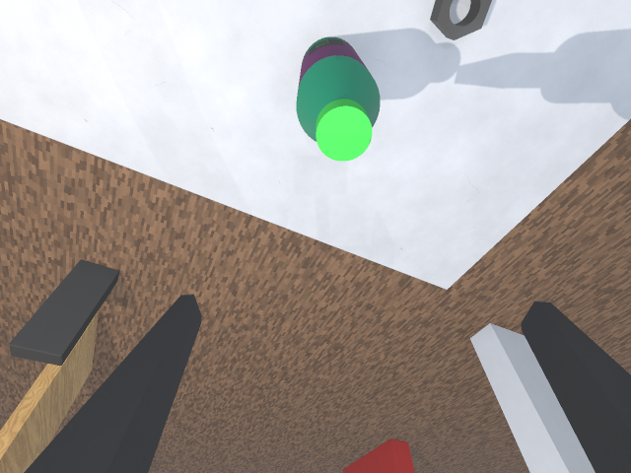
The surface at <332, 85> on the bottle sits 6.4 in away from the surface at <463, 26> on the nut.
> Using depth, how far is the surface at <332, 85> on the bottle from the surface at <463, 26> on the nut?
6.4 in
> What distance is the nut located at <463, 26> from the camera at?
Approximately 10.4 in
